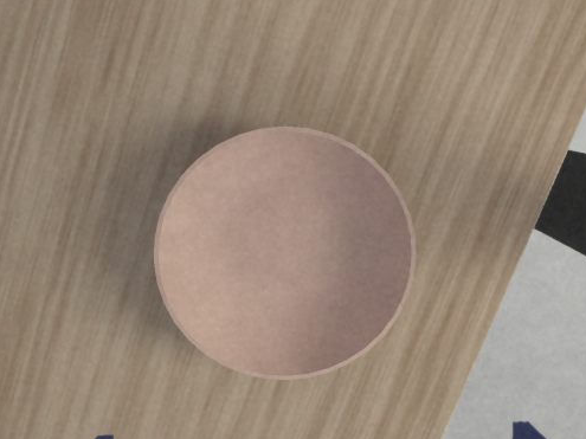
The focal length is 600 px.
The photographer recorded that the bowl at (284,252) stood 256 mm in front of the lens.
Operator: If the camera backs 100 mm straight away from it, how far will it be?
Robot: 356 mm
